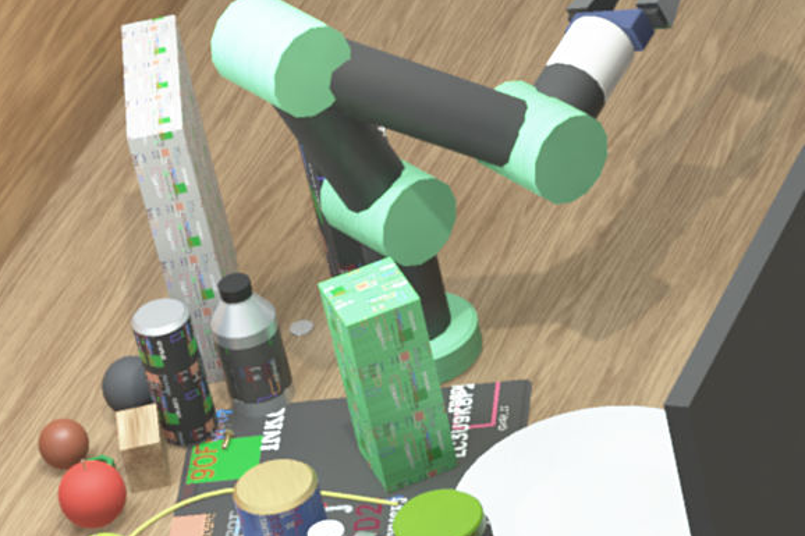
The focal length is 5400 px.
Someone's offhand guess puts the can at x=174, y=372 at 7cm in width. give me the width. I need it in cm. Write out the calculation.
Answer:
Depth ≈ 482.9 cm
Edge pixels: (147, 380), (202, 365)
Size in pixels = √((202 - 147)² + (380 - 365)²) = 57 px
True size = depth × size in pixels / focal length = 482.9 × 57 / 5400 = 5.1 cm
